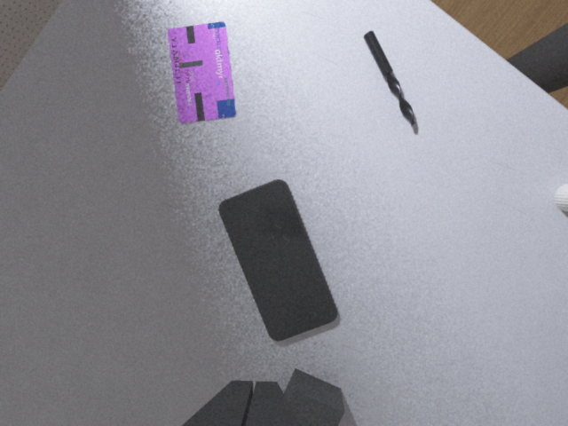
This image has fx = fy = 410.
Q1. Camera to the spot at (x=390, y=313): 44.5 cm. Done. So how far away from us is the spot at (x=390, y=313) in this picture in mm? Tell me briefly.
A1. The depth is 445 millimeters.

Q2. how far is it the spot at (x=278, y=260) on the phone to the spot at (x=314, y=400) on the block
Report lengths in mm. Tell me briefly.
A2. It comes to 145 millimeters.

